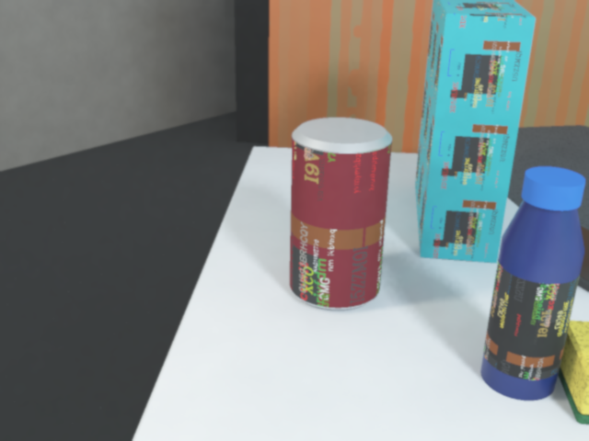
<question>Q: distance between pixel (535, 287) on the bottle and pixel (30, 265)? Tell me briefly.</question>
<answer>Measured point to point, pixel (535, 287) on the bottle and pixel (30, 265) are 74.7 in apart.</answer>
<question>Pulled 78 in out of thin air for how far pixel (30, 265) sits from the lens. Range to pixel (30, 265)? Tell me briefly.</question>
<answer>The z-distance from the camera to pixel (30, 265) is 80.2 in.</answer>
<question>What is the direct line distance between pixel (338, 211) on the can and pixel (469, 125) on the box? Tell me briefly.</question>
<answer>Between pixel (338, 211) on the can and pixel (469, 125) on the box, the distance is 5.3 in.</answer>
